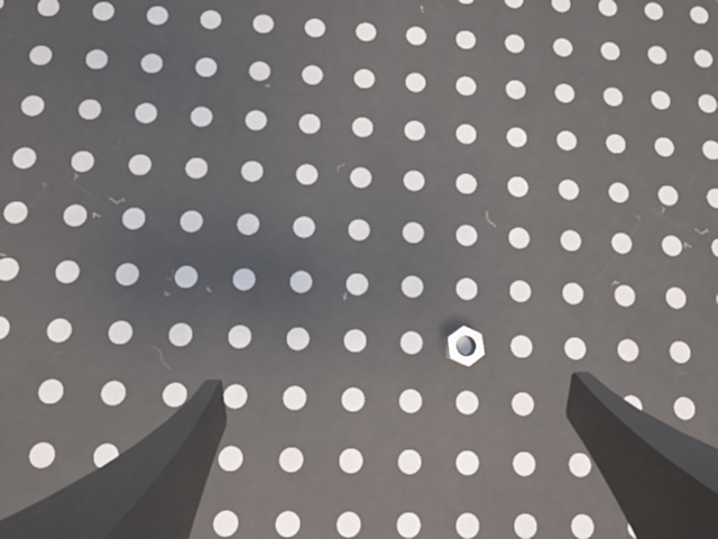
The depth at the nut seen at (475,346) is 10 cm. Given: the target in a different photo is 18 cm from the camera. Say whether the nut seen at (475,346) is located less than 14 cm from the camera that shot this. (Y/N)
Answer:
Y.
